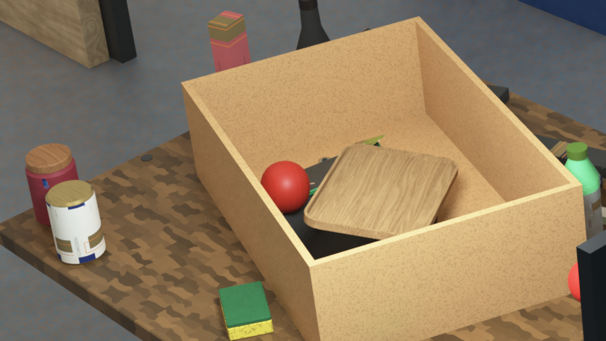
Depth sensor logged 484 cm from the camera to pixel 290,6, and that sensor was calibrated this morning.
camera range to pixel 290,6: 484 cm
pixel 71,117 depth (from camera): 454 cm
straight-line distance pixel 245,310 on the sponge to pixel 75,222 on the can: 28 cm
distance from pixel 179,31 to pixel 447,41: 59 cm
